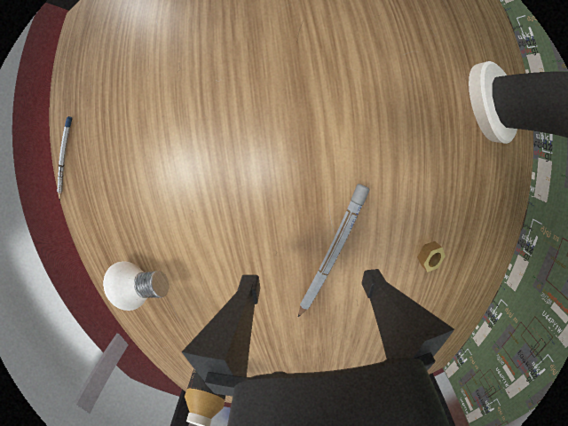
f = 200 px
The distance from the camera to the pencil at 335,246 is 5.9 inches.
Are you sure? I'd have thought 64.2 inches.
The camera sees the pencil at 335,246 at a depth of 5.9 inches.
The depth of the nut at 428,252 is 6 inches.
